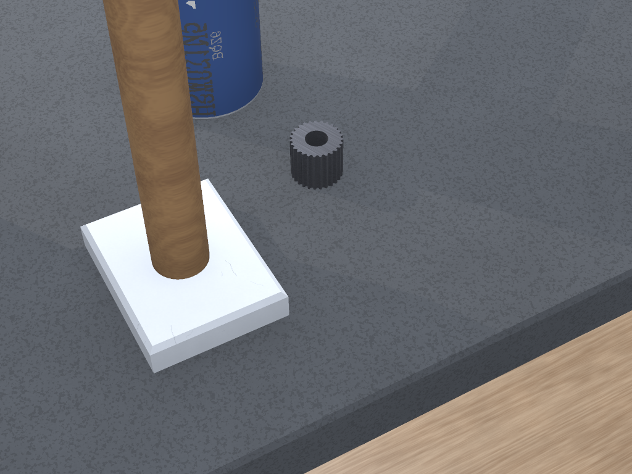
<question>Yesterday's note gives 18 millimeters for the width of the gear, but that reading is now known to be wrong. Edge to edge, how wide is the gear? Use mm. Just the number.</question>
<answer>22</answer>
